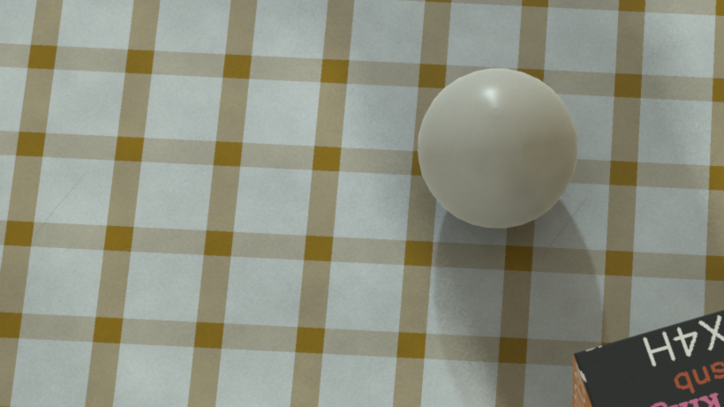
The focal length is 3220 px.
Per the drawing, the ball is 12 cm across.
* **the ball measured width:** 12 cm
